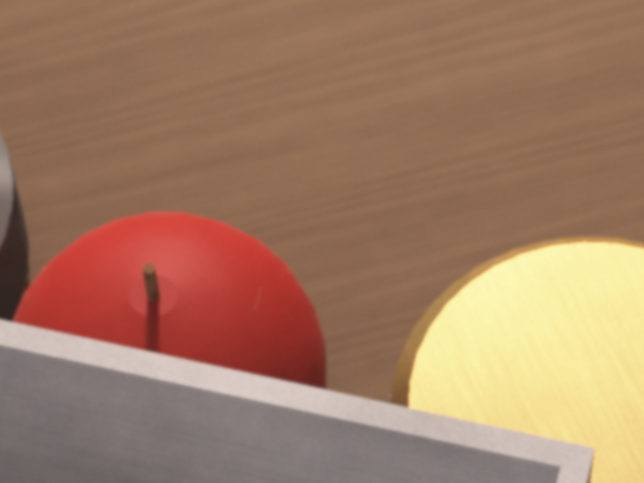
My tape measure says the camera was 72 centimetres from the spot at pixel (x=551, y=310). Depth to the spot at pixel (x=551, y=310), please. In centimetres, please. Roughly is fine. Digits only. 72
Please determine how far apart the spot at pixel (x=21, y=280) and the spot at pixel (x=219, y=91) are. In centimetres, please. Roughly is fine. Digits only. 10
